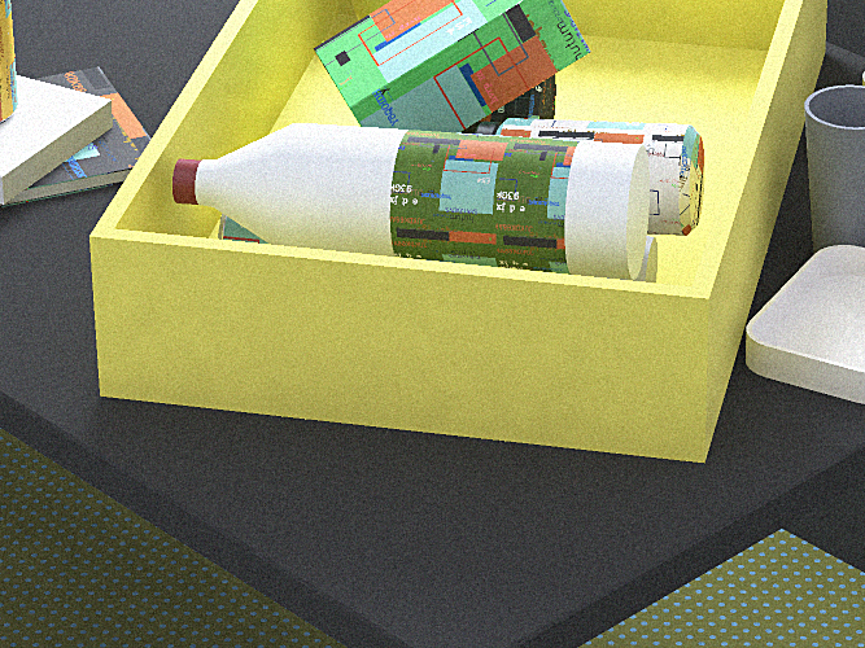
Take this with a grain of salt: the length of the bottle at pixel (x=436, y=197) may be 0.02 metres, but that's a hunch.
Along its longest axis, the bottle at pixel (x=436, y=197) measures 0.32 metres.
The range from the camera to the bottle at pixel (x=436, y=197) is 2.29 metres.
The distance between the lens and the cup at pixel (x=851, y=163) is 2.42 metres.
